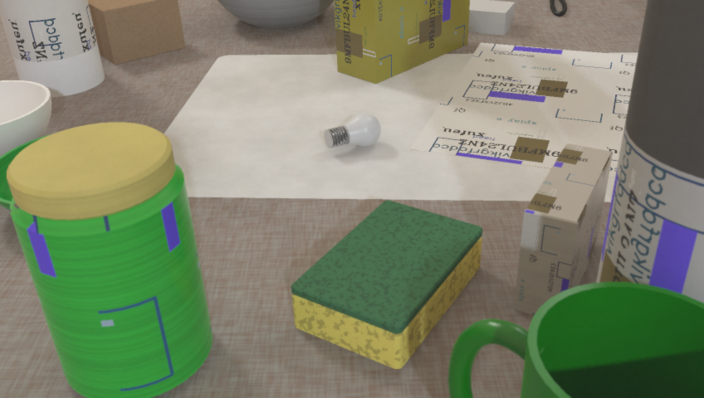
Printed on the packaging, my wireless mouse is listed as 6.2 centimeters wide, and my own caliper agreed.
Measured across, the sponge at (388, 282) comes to 7.8 centimeters.
